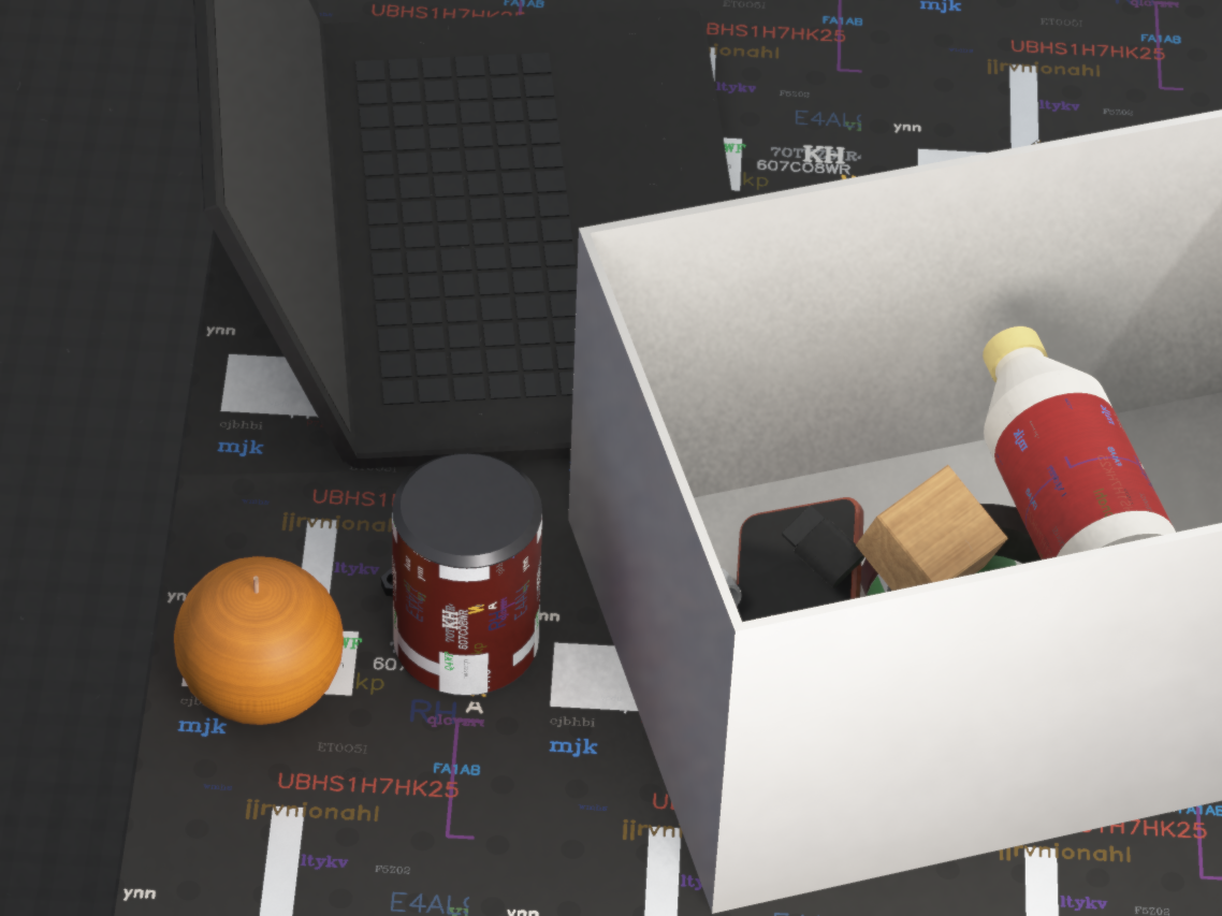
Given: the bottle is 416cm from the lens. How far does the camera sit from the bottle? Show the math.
Depth = 416.0 cm (your figure)
So the depth is 416.0 cm.
